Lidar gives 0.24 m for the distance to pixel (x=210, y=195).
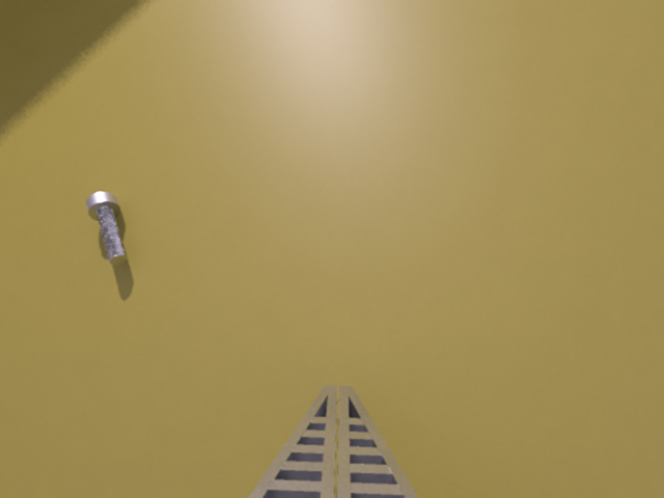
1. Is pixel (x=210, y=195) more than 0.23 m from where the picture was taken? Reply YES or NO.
YES
